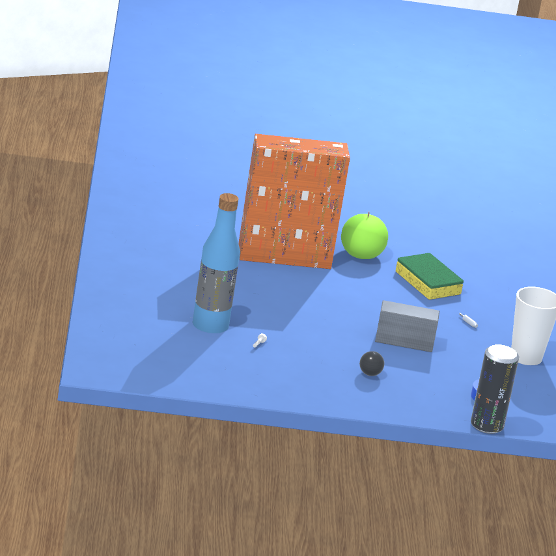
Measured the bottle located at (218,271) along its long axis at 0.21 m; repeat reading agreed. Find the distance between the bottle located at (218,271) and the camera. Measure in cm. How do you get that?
True size ≈ 21.0 cm (as stated)
Endpoints: (209, 332), (229, 193)
Size in pixels = √((229 - 209)² + (332 - 193)²) = 140 px
Focal length ≈ 2420 px
Distance from the camera = focal length · true size / size in pixels = 2420 · 21.0 / 140 = 363.0 cm
